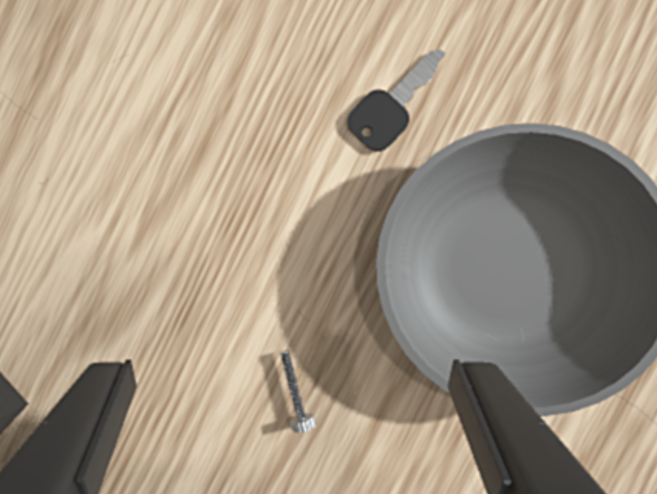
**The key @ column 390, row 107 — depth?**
Relative to the camera, the key @ column 390, row 107 sits at a depth of 0.188m.

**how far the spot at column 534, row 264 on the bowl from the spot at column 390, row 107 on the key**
The segment joining the spot at column 534, row 264 on the bowl and the spot at column 390, row 107 on the key has a length of 0.078m.

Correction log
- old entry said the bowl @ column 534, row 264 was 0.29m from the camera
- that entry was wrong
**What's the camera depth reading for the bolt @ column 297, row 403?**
The camera is separated from the bolt @ column 297, row 403 by 0.186m.

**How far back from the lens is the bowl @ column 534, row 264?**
Relative to the camera, the bowl @ column 534, row 264 sits at a depth of 0.185m.

